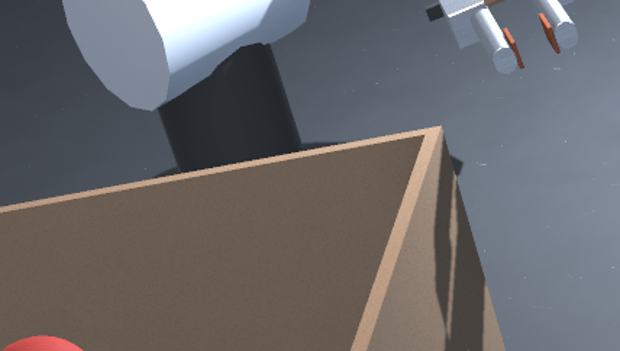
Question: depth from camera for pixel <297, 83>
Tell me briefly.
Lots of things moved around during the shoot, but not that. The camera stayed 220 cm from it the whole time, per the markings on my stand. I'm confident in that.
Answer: From what you told me, 220 cm.

